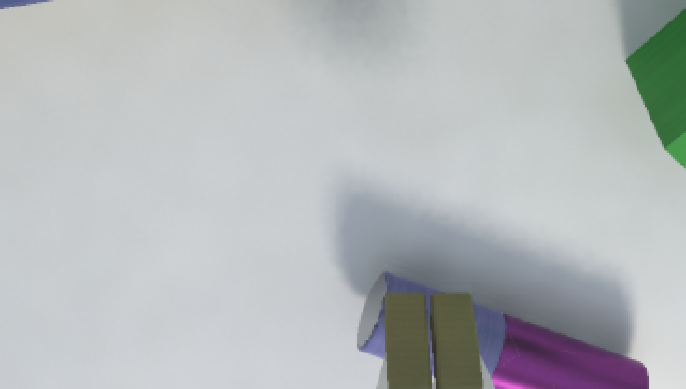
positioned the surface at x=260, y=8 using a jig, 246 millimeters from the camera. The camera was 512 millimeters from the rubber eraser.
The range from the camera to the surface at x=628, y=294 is 280 millimeters.
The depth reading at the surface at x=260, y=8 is 246 millimeters.
